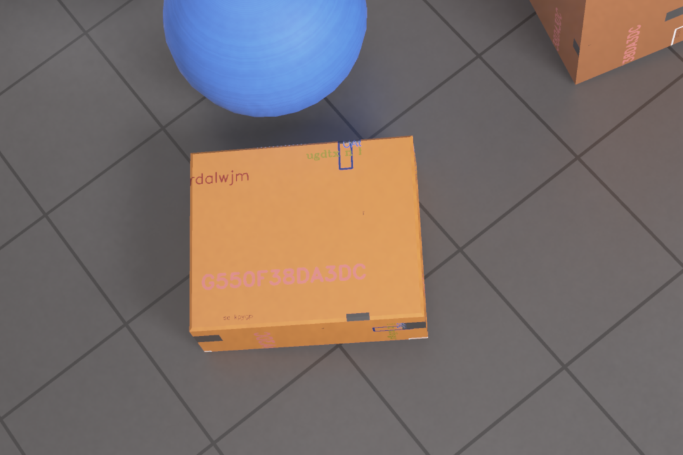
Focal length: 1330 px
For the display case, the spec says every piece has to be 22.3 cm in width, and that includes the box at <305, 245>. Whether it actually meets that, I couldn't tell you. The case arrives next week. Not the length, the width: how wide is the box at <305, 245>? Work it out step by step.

Depth: about 35.1 cm
Edge pixels: (189, 252), (420, 236)
Apparent span = sqrt((420 - 189)^2 + (252 - 236)^2) = 232 px
Actual span = depth * apparent span / focal length = 35.1 * 232 / 1330 = 6.1 cm
